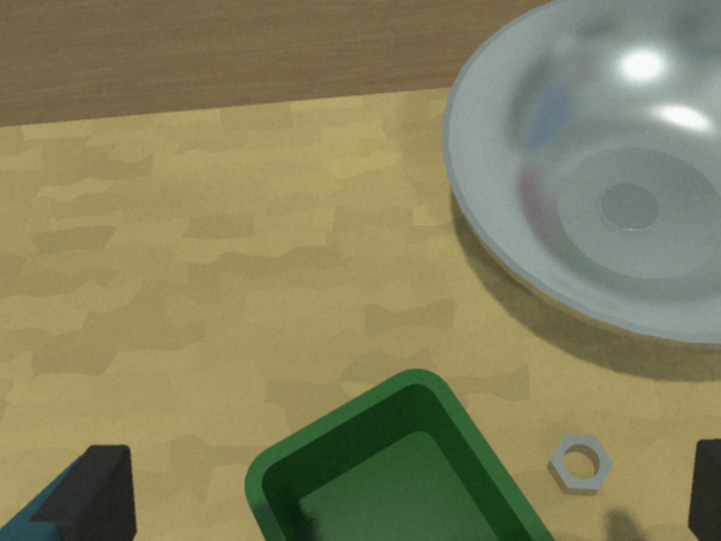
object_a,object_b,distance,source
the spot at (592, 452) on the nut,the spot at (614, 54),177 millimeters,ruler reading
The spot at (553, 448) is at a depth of 244 millimeters.
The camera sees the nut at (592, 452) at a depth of 236 millimeters.
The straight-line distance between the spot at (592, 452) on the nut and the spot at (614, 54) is 177 millimeters.
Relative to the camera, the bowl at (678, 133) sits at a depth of 305 millimeters.
